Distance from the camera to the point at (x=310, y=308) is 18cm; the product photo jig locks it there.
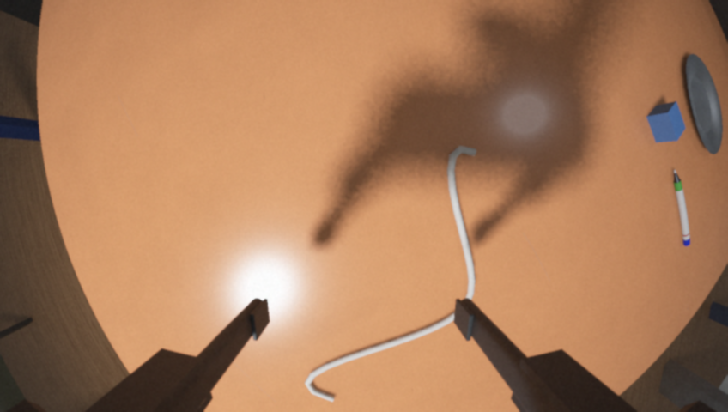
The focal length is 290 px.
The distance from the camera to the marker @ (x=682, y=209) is 17.3cm.
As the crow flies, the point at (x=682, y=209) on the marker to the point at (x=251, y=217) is 39.8cm.
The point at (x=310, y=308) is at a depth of 18cm.
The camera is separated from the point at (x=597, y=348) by 18.9cm.
